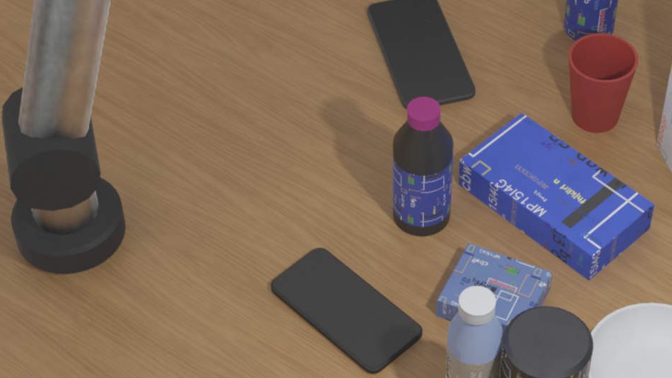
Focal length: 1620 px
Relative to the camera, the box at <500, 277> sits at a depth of 1.48 meters.
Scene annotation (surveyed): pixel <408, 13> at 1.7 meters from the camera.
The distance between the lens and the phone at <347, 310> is 1.45 meters.
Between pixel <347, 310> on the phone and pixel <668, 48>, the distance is 0.47 meters.
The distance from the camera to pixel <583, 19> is 1.64 meters.
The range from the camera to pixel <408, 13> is 1.7 meters.
